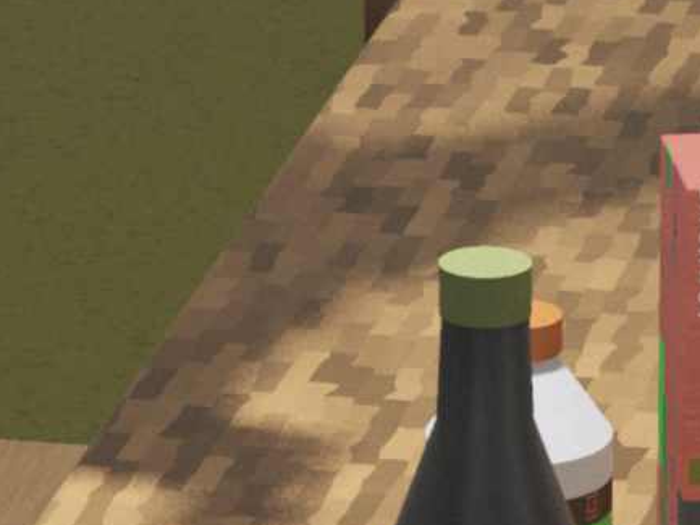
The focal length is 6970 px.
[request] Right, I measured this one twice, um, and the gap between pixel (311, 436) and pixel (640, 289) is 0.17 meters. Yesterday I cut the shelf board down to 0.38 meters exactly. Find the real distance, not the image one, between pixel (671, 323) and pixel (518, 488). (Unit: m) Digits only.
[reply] 0.24
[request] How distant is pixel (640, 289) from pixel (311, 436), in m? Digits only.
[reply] 0.17
